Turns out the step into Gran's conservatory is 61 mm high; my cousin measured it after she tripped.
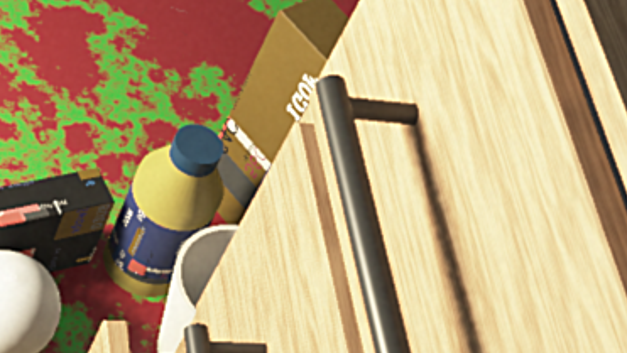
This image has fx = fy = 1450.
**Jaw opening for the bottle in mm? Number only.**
51

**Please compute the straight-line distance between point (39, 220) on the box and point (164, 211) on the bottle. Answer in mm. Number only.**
74

